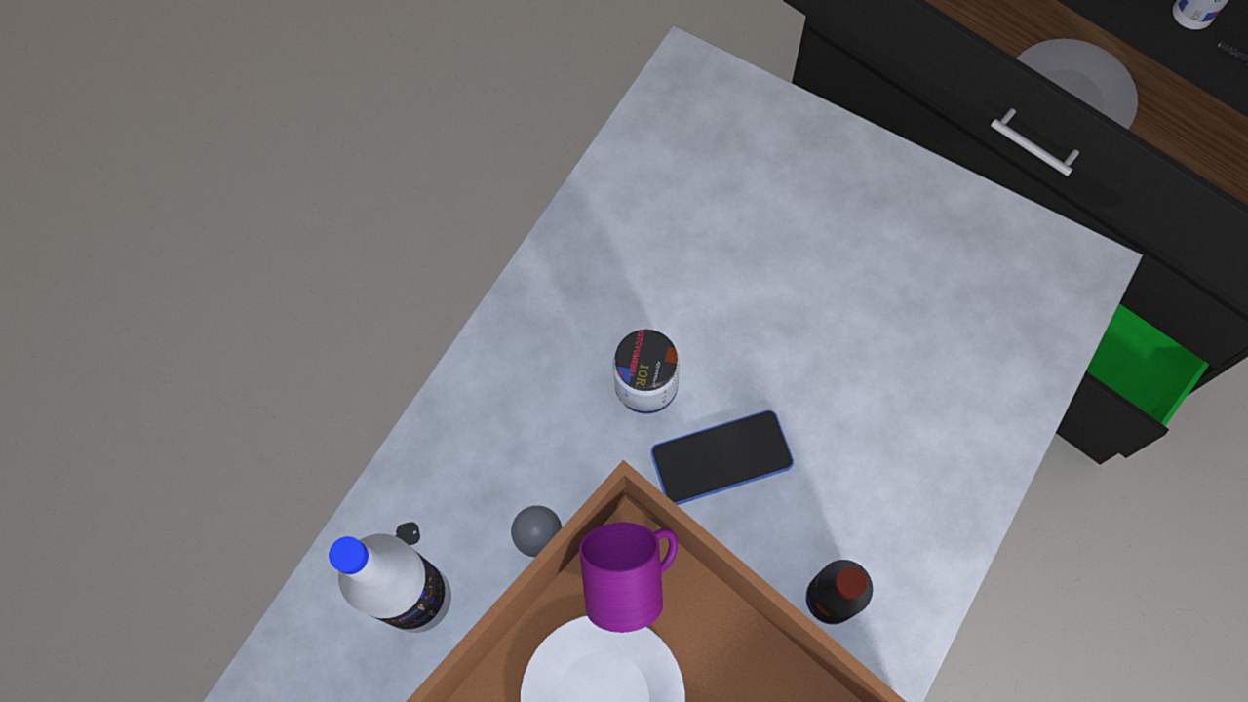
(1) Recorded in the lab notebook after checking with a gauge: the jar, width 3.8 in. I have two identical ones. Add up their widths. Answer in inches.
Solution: 7.6
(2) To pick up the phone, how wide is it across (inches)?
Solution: 3.9
